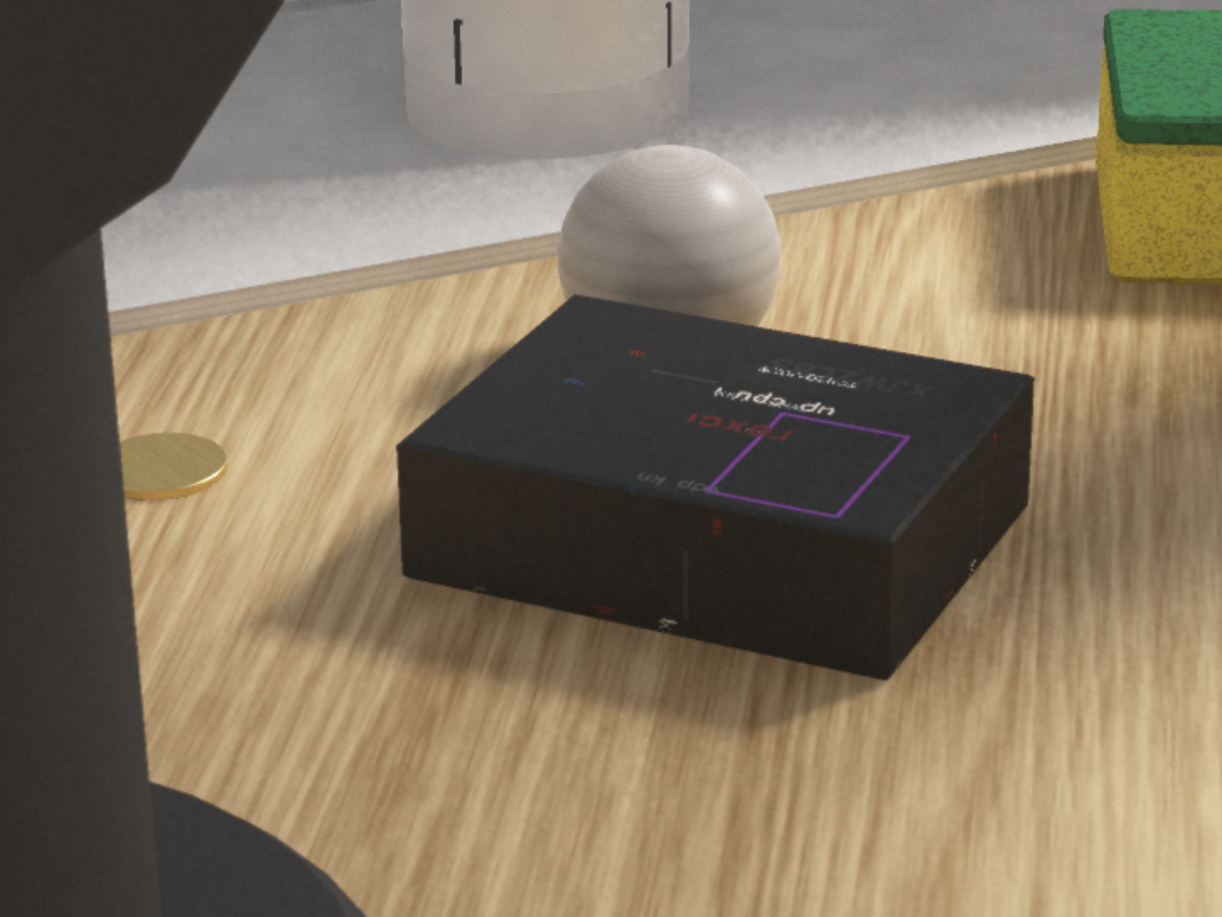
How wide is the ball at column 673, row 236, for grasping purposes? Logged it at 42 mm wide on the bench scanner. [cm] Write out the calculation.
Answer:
Real size = 4.2 cm (given)
There's nothing to calculate: the width is 4.2 cm.
